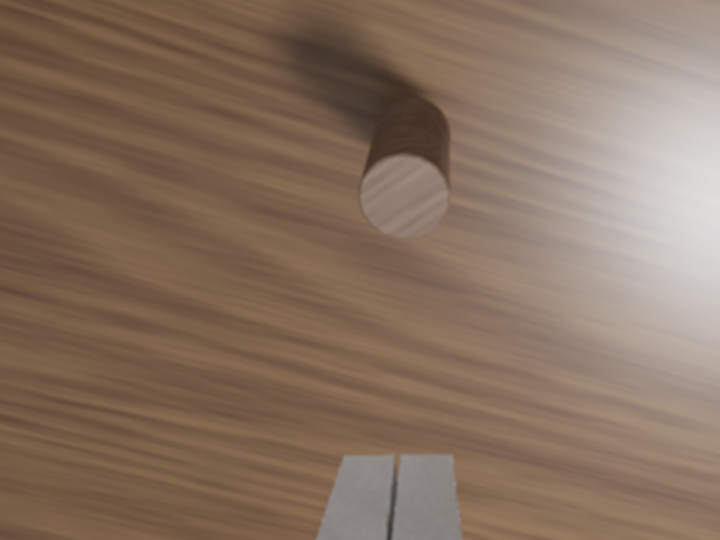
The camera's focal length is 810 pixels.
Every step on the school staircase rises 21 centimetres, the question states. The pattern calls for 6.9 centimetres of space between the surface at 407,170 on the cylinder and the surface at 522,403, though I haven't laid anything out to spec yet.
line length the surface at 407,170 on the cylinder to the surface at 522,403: 13.1 centimetres
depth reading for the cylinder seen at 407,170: 20.7 centimetres
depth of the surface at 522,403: 30.2 centimetres
